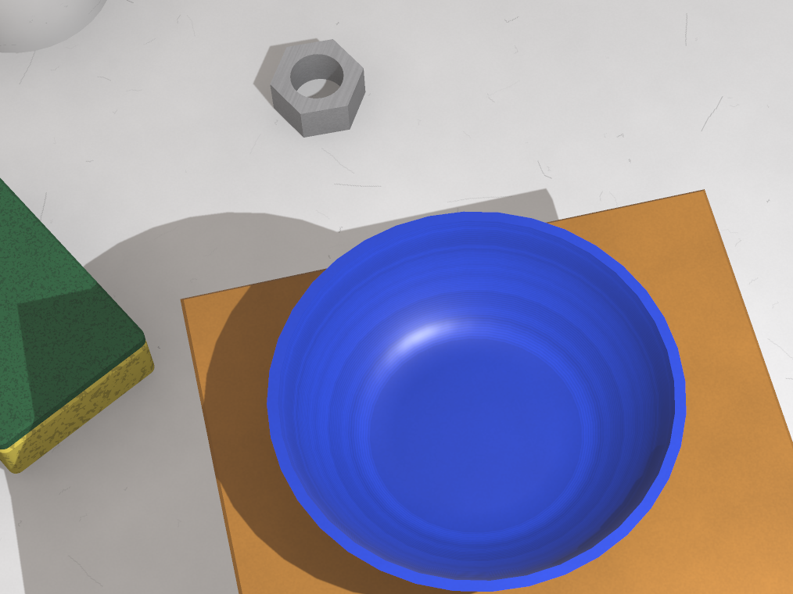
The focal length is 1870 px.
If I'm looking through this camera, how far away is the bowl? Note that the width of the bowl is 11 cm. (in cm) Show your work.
Real size = 11.0 cm (given)
Edges: (267, 401), (685, 401)
Apparent size = 685 − 267 = 418 px
Depth = focal length × real size / apparent size = 1870 × 11.0 / 418 = 49.2 cm
